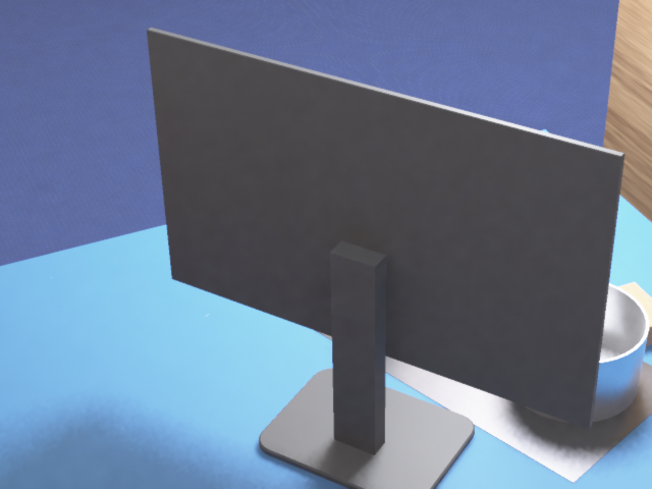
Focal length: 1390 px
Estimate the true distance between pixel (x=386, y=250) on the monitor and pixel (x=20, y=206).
201 centimeters.
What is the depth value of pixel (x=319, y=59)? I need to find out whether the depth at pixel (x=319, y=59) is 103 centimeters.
392 centimeters.
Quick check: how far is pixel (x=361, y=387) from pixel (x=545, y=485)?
24 centimeters.
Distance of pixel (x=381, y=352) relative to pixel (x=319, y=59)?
246 centimeters.
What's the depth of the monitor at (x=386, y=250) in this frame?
148 centimeters.
